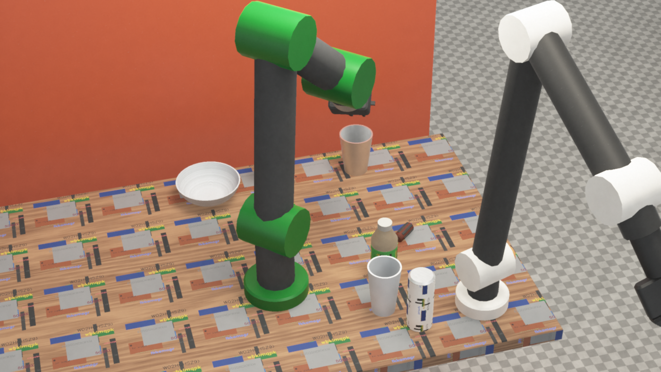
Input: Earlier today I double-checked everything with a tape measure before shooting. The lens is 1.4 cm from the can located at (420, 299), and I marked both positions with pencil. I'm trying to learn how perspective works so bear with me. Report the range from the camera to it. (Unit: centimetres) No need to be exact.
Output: It looks closer to 233 cm, so I'd double-check that 1.4 cm.
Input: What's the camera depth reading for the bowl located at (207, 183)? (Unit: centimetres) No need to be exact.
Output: 277 cm.
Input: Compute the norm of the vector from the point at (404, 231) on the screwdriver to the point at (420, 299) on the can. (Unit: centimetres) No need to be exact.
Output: 30 cm.
